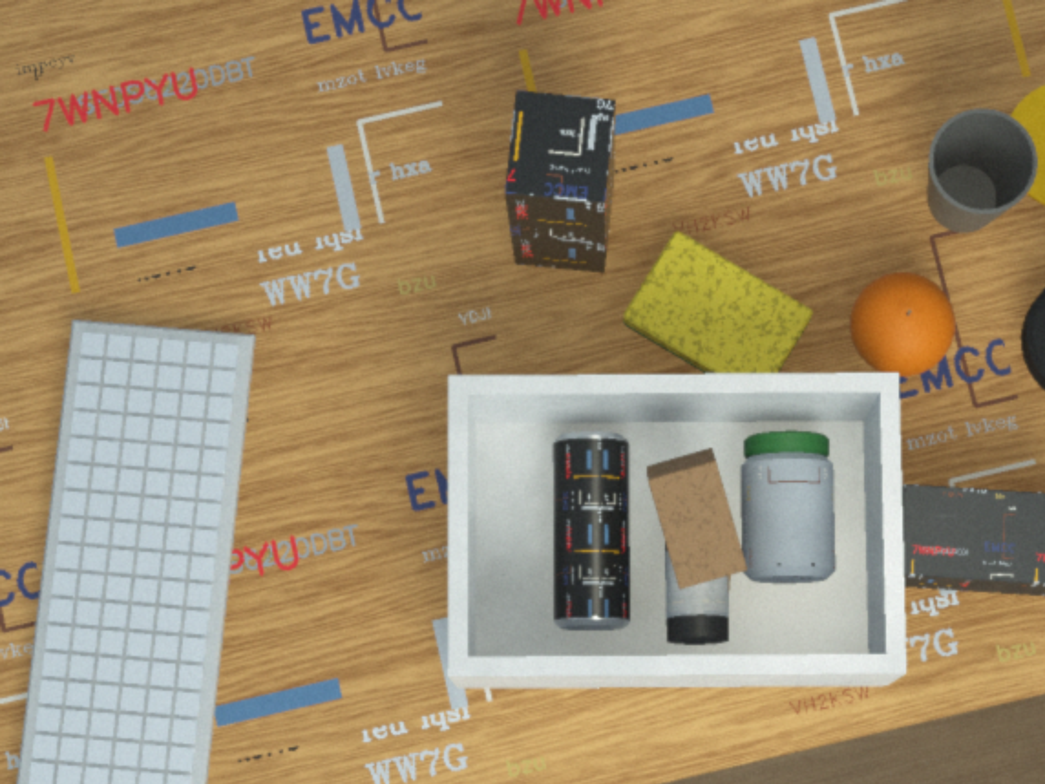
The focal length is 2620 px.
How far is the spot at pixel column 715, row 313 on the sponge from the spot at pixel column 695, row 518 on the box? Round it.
Roughly 0.2 m.
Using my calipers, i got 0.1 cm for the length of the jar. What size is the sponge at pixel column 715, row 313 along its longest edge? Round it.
Roughly 0.1 m.
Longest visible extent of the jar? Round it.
I think there's been a mix-up: it looks like 0.1 m, not 0.1 cm.
